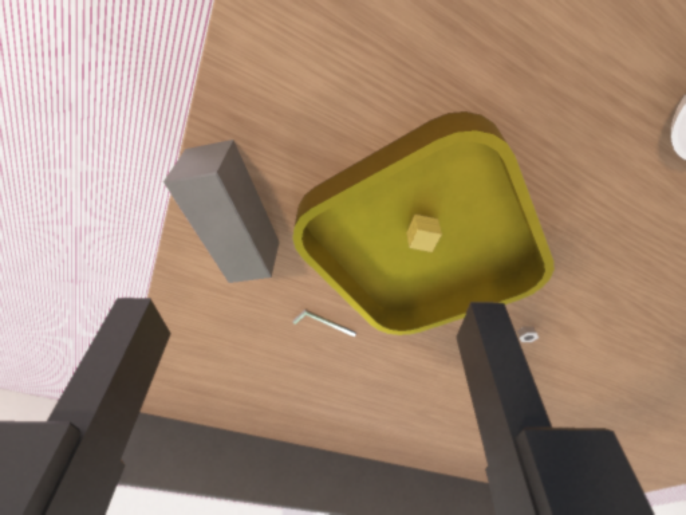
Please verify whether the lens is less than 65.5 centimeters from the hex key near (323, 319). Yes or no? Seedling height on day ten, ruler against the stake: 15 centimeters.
Yes.
